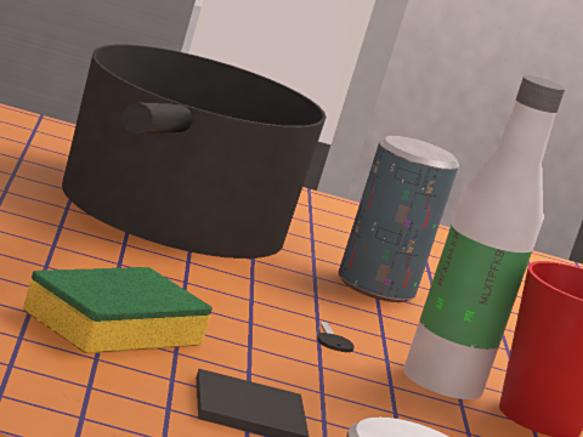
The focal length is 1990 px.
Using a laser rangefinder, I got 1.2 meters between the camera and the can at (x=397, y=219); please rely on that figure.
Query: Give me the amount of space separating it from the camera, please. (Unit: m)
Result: 1.2 meters.
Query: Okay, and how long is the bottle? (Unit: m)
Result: About 0.18 meters.
